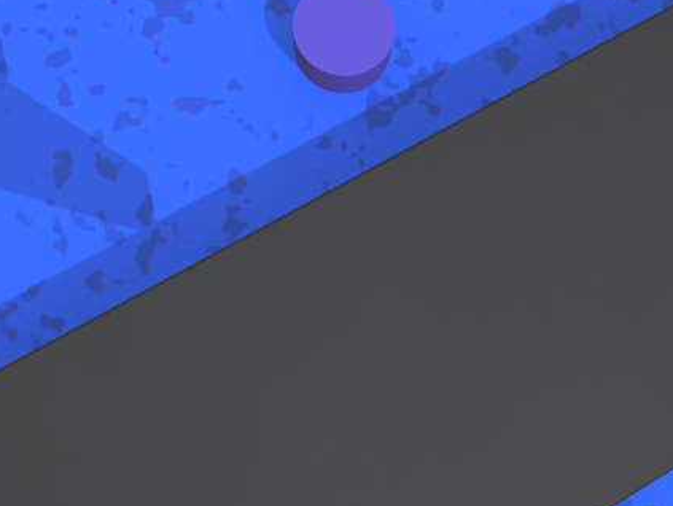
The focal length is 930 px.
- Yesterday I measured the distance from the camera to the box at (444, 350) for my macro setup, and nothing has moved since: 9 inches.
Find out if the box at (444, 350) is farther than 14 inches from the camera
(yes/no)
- no
